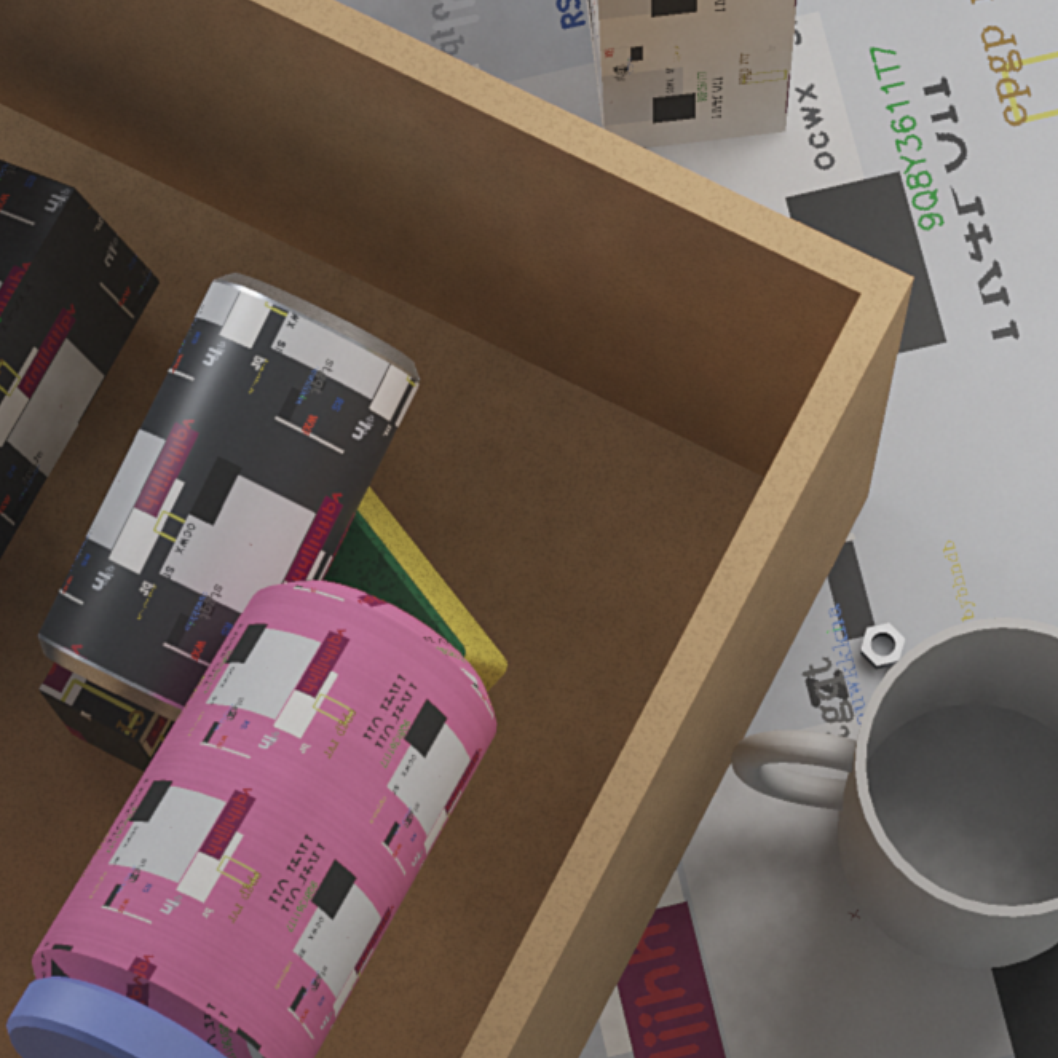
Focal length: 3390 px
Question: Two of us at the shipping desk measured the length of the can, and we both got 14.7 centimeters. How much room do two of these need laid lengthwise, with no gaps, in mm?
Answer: 294 millimetres

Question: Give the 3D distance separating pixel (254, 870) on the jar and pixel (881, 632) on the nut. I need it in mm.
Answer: approx. 374 millimetres

